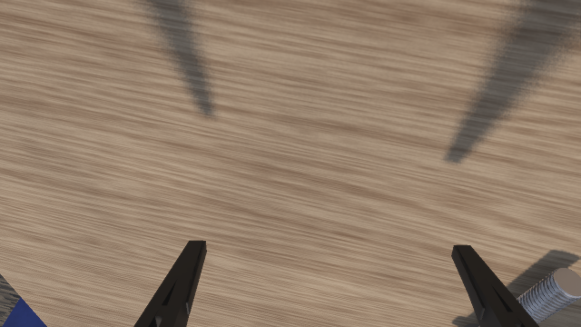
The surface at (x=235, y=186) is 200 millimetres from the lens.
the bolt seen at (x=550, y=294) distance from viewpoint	187 millimetres
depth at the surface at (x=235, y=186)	200 millimetres
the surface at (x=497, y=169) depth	161 millimetres
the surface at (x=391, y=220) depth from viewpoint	195 millimetres
